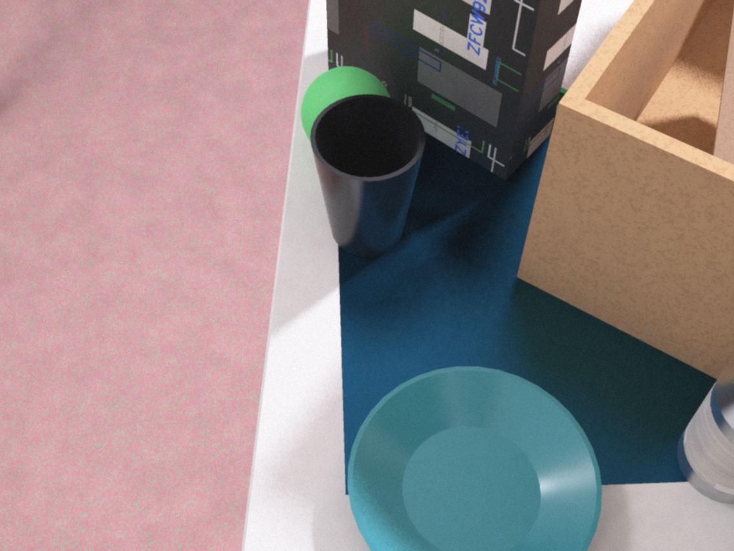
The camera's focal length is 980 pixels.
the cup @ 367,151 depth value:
67.2 centimetres
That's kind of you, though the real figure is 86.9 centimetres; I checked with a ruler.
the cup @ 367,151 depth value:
86.9 centimetres
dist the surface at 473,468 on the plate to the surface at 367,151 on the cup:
29.1 centimetres
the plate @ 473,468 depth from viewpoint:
76.6 centimetres
